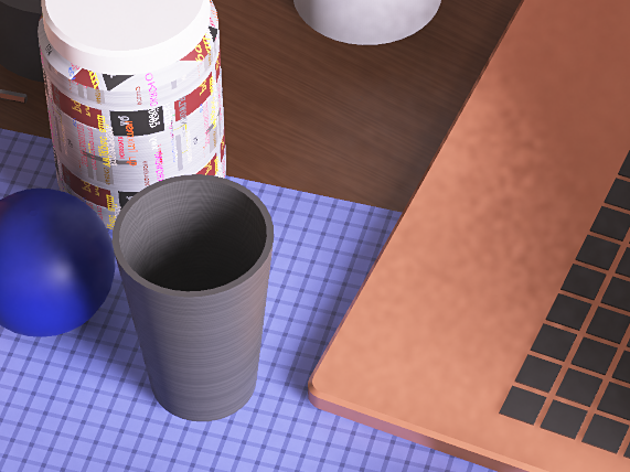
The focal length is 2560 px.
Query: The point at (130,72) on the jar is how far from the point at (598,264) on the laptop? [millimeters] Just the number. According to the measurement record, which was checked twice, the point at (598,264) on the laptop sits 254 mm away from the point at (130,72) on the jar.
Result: 254
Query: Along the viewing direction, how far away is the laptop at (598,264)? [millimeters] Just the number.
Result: 1280
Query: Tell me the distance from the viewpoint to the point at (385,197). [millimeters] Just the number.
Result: 1330
